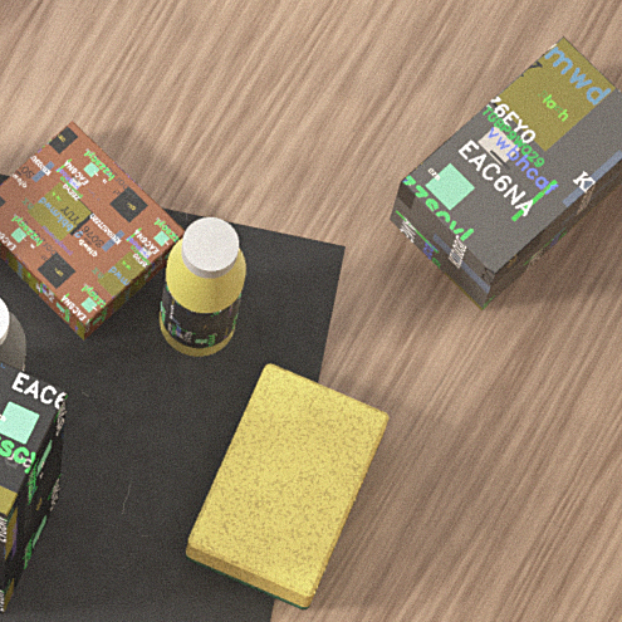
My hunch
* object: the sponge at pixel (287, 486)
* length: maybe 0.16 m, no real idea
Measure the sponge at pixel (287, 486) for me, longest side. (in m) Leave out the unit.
0.12
